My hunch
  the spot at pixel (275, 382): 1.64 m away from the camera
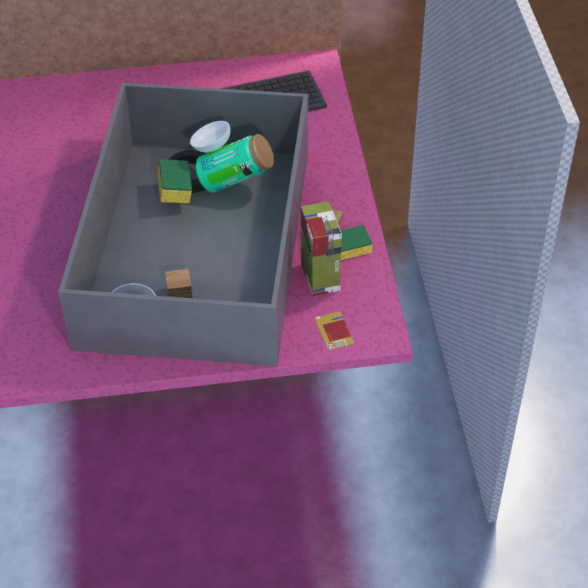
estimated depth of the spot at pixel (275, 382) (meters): 3.21
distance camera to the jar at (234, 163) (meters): 2.62
